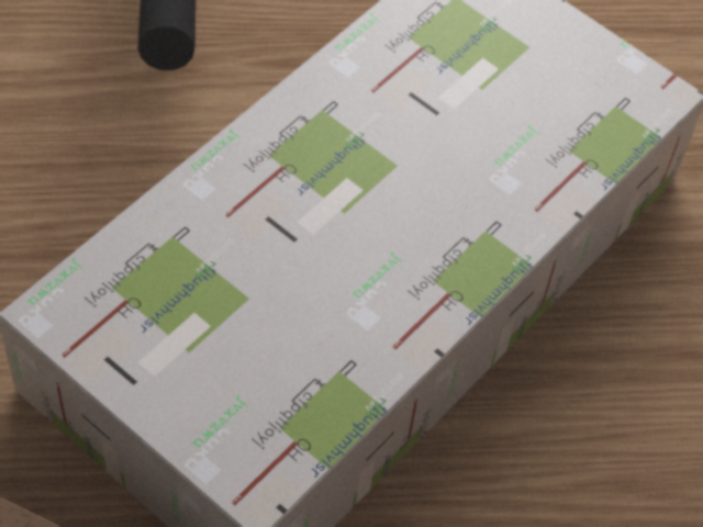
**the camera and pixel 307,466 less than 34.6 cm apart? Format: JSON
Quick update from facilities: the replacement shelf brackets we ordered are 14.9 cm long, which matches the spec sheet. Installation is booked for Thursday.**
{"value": false}

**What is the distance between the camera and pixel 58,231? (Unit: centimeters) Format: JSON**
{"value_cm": 65.3}

